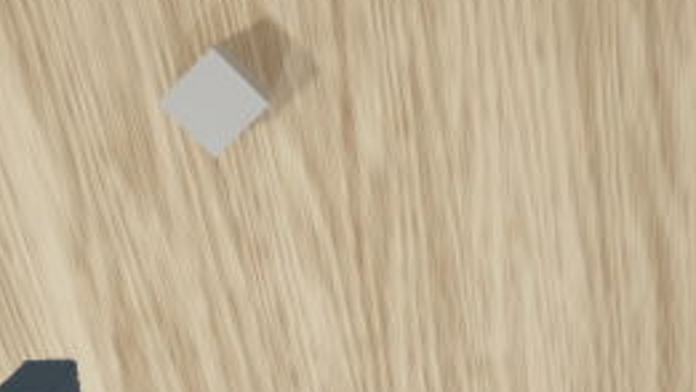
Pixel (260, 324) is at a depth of 0.368 m.
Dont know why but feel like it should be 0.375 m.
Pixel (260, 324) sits 0.368 m from the camera.
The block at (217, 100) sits 0.299 m from the camera.
